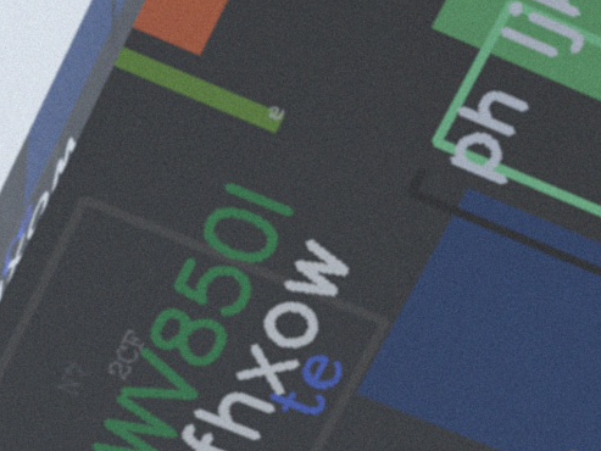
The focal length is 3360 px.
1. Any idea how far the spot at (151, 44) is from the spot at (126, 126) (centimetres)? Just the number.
1.1
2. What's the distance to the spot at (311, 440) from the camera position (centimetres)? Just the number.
41
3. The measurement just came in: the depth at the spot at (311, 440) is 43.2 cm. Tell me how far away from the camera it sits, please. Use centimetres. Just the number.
43.2
